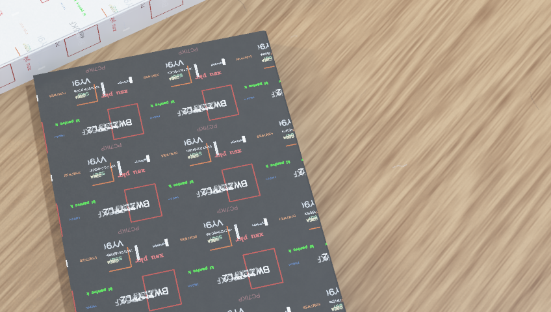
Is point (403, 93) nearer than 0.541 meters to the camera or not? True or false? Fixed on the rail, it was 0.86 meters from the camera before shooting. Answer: false
